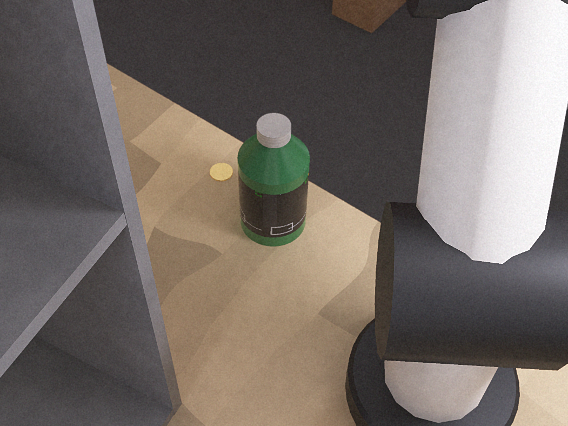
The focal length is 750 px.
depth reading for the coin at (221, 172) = 79.1 centimetres
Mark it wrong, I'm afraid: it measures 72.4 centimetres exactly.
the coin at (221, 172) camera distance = 72.4 centimetres
